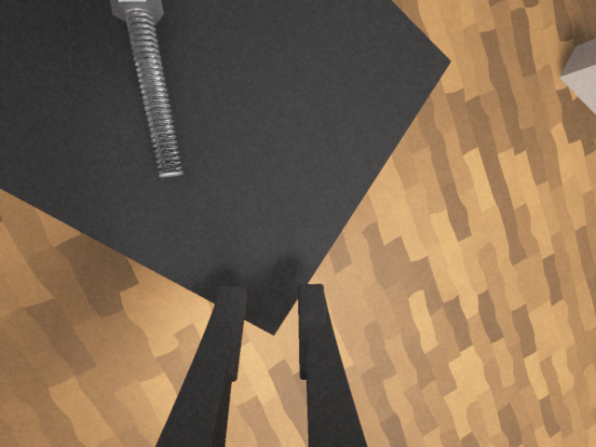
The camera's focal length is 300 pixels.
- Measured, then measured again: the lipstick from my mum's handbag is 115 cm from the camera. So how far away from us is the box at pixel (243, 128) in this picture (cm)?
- 11 cm.
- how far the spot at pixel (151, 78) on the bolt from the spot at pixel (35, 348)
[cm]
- 17 cm.
